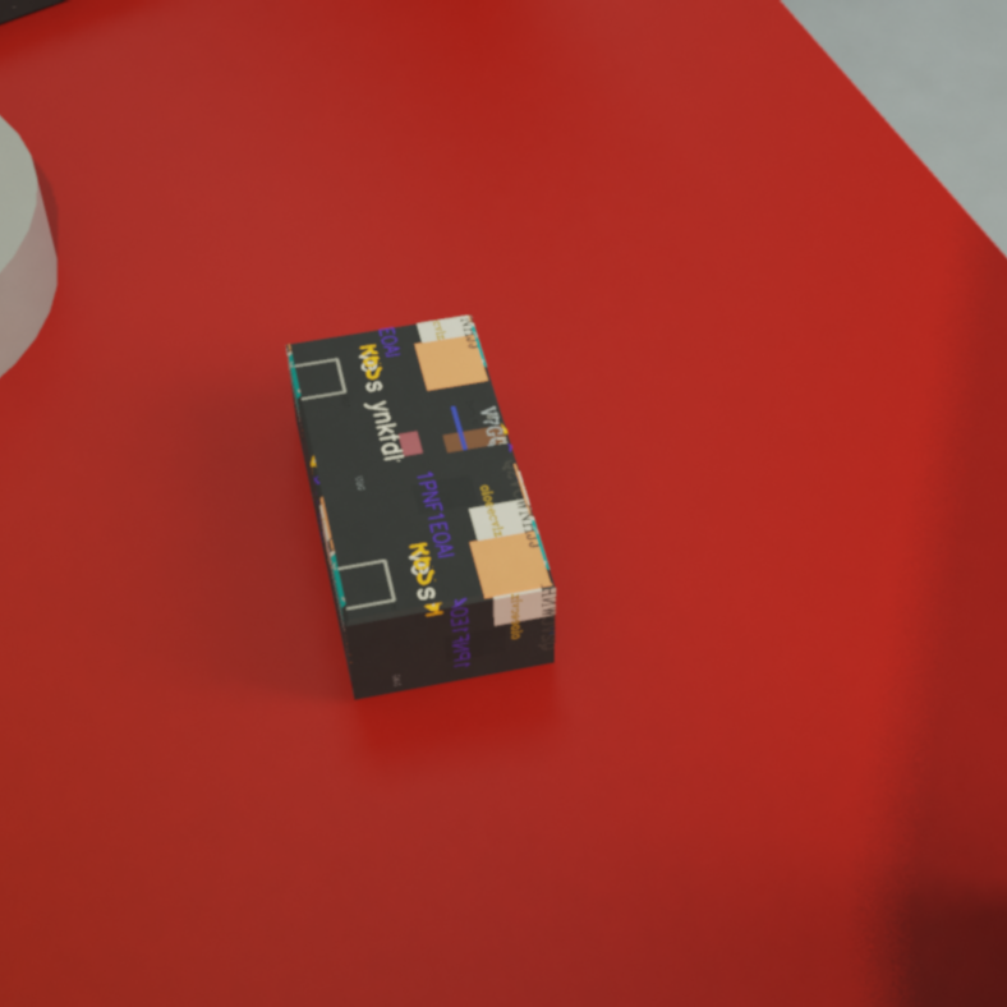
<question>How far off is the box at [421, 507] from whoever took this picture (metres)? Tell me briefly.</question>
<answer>Depth: 0.36 meters.</answer>
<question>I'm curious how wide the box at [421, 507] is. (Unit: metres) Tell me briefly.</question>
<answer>Around 0.039 meters across.</answer>
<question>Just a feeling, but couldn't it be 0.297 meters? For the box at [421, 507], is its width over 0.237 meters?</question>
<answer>Nope.</answer>
